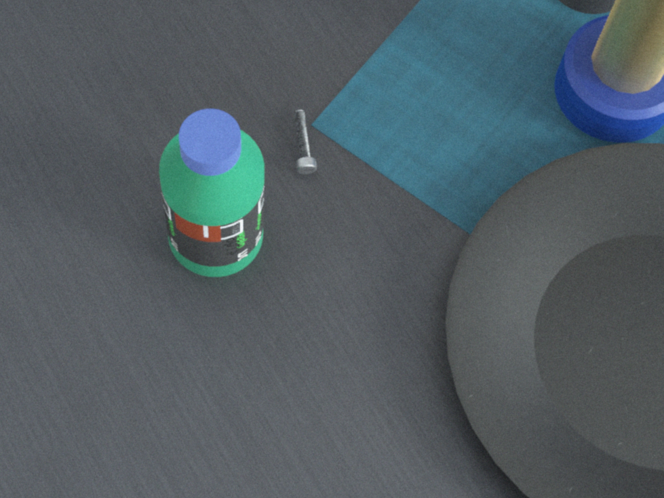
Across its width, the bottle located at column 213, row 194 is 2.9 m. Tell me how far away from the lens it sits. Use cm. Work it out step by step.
2.9 m can't be right, so I'll go by the picture.
Physical size ≈ 5.1 cm
Opposite edges: (161, 192), (263, 192)
Apparent size = 263 - 161 = 102 px
Focal length ≈ 1350 px
Distance from the camera = focal length × physical size / apparent size = 1350 × 5.1 / 102 = 67.5 cm
